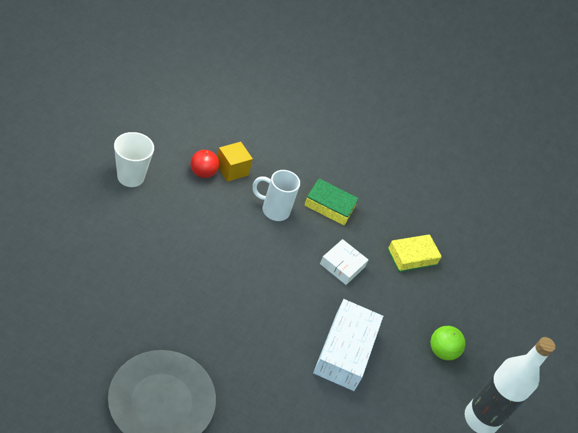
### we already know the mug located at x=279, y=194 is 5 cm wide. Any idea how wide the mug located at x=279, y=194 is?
5 cm.

